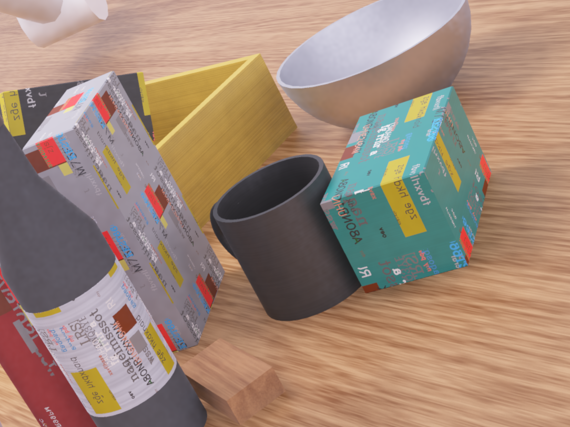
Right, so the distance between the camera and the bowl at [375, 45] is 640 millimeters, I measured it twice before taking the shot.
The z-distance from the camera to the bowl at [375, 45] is 640 millimeters.
